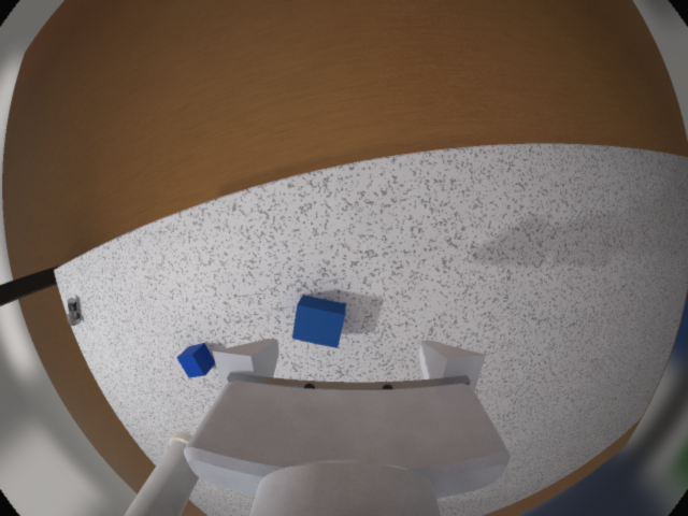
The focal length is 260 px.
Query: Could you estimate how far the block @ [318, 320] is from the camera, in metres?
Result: 0.243m
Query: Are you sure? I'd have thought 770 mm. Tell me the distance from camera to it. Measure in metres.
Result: 0.243m
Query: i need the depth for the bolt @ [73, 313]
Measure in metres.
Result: 0.279m
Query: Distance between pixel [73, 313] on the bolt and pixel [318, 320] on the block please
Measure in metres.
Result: 0.478m
